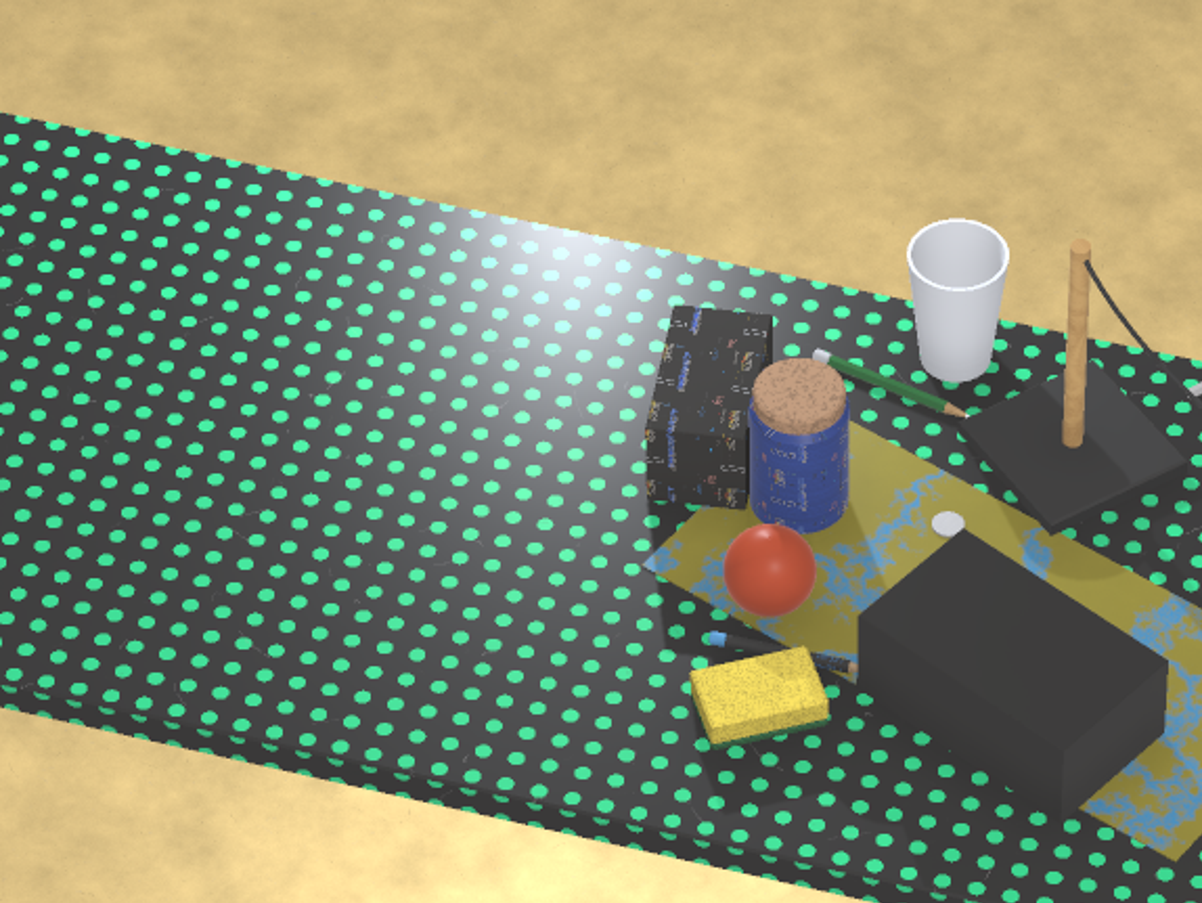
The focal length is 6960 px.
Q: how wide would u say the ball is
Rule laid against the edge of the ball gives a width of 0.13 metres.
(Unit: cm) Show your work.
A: True size = 13.0 cm (your figure)
So the width is 13.0 cm.
